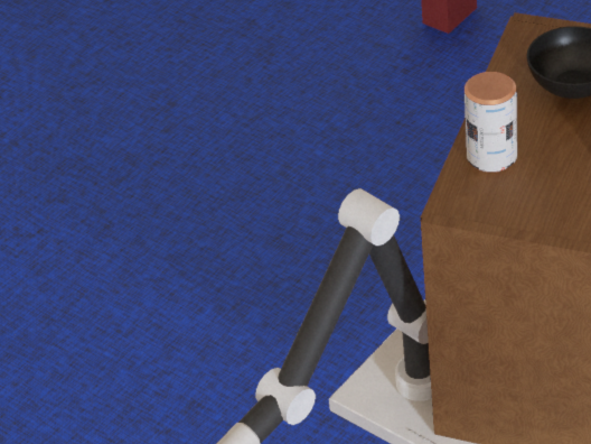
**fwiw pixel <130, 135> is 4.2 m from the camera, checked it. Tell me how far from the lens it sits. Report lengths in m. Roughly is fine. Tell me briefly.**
That's 4.2 m.

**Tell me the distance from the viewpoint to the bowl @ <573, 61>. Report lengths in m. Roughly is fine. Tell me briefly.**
The camera is 2.4 m from the bowl @ <573, 61>.

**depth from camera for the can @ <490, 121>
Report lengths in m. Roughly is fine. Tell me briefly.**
Depth: 2.2 m.

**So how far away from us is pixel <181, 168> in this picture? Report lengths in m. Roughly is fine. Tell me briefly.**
4.1 m from the camera.

